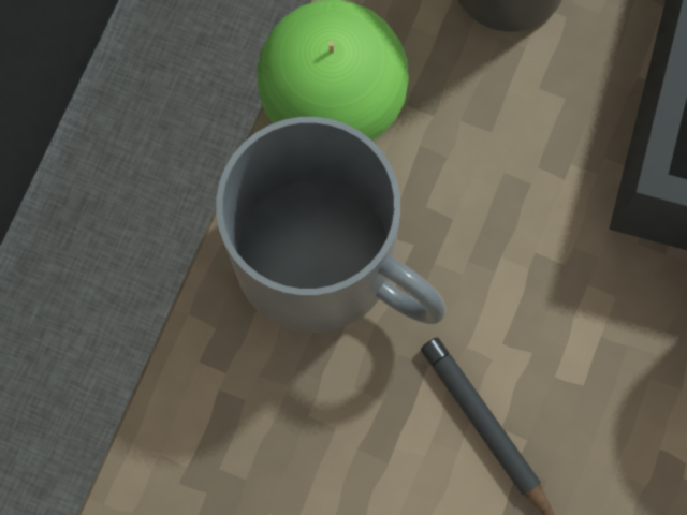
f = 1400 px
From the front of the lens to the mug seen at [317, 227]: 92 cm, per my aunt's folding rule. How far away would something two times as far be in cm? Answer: That comes to 184 cm.
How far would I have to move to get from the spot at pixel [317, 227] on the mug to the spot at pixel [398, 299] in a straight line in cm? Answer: Straight line: 8.1 cm.
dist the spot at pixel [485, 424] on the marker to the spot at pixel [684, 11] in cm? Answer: It comes to 28.4 cm.
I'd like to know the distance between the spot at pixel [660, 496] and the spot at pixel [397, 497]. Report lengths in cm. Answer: Straight line: 16.6 cm.
